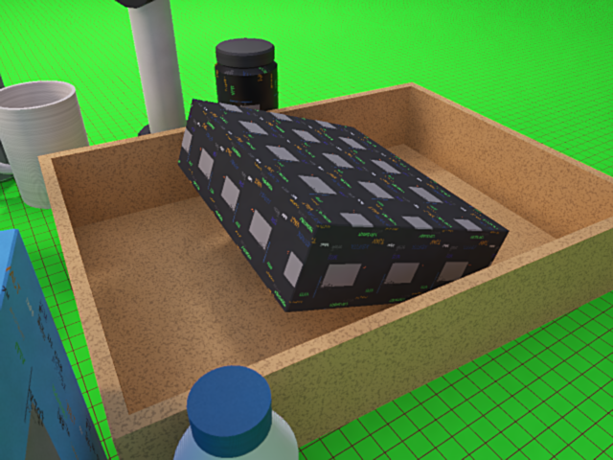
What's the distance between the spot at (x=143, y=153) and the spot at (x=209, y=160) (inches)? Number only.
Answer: 4.2
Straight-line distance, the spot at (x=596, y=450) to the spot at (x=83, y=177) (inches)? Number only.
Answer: 17.1
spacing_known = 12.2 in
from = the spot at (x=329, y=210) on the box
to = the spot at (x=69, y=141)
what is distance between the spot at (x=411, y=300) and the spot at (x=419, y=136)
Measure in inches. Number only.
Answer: 13.6
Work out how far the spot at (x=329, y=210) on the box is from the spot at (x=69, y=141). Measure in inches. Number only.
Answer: 12.2
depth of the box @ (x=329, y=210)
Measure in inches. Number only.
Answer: 11.7
